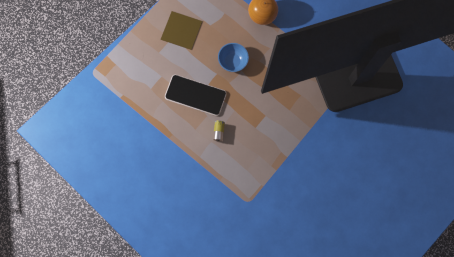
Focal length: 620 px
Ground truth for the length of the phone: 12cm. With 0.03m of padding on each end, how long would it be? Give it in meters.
0.18
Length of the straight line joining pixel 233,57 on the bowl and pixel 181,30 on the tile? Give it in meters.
0.13
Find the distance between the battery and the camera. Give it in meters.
1.26
